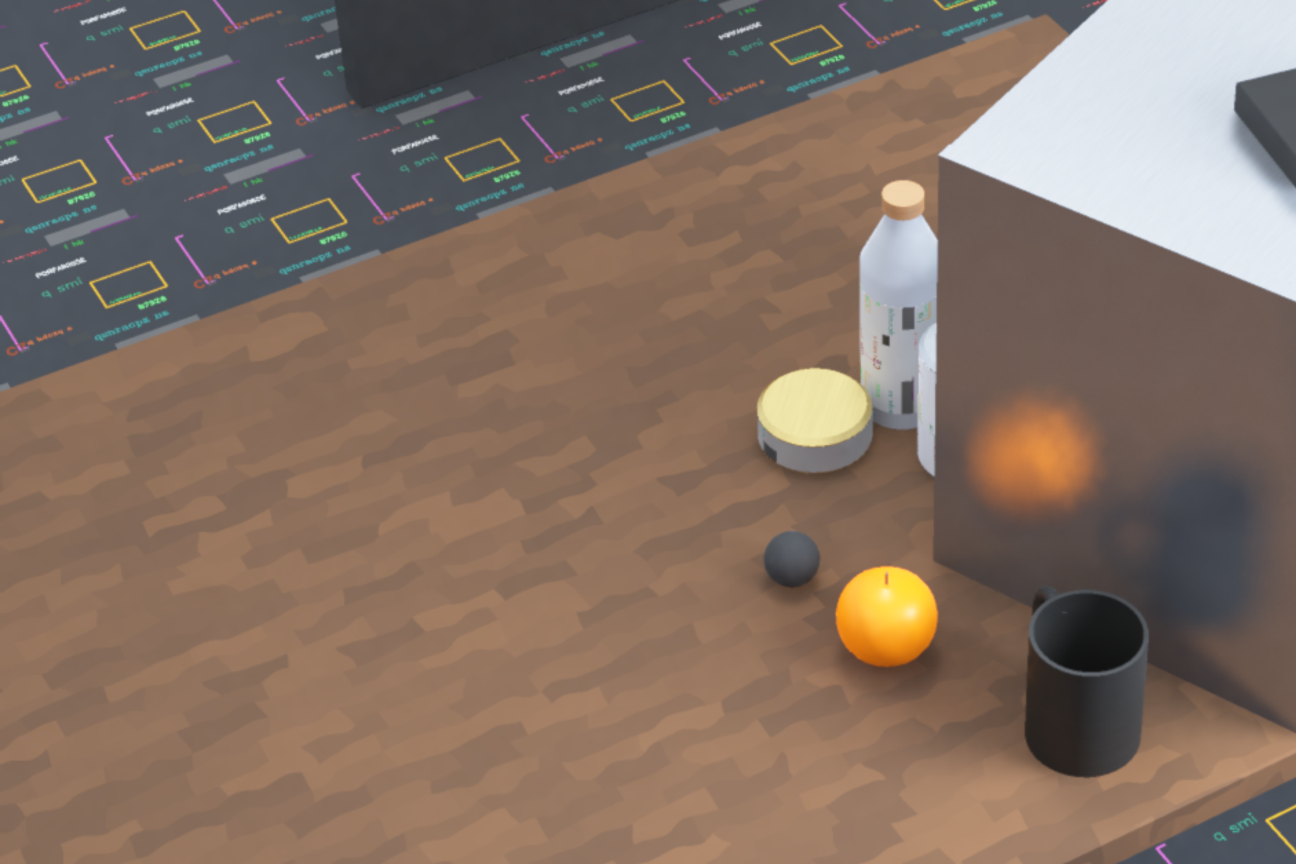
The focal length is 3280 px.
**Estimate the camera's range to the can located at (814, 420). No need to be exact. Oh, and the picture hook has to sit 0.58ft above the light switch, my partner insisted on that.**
8ft

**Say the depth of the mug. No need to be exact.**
7ft

